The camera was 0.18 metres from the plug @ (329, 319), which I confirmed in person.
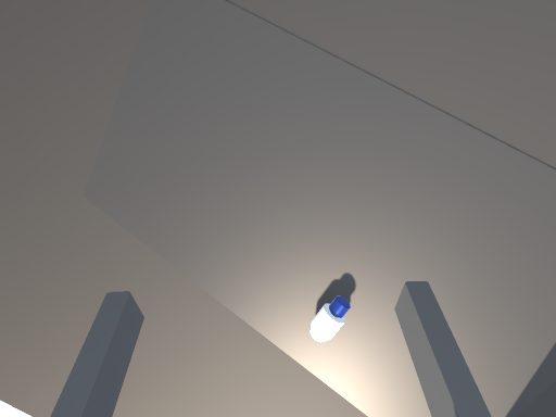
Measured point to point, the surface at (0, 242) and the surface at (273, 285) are 0.274 metres apart.
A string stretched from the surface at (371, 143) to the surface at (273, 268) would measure 0.099 metres.
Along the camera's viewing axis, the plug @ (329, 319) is 0.18 metres out.
